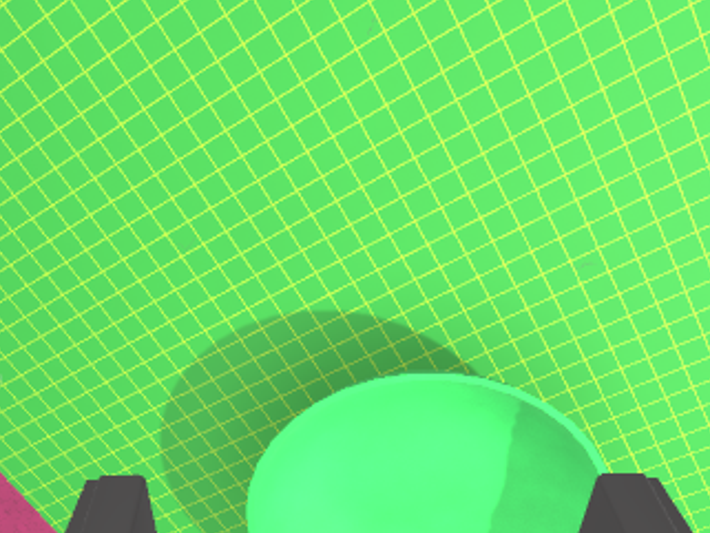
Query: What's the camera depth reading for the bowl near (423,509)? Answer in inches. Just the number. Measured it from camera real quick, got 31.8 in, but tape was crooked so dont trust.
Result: 12.1
